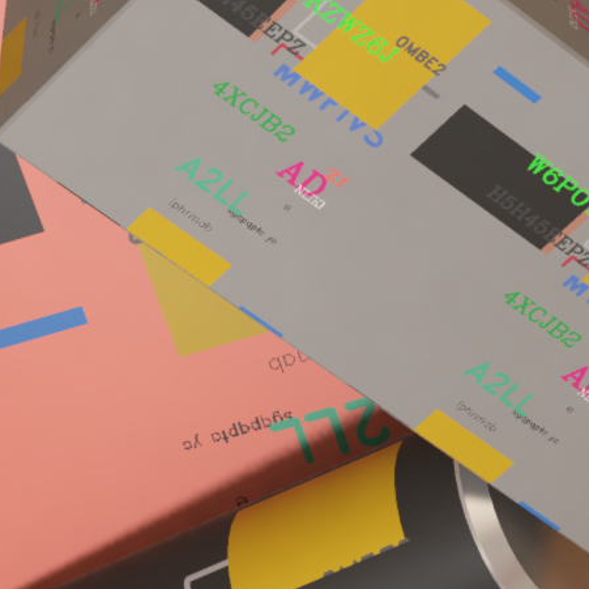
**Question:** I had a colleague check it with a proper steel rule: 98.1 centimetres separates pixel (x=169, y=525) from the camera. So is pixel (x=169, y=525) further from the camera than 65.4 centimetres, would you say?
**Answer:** Yep.

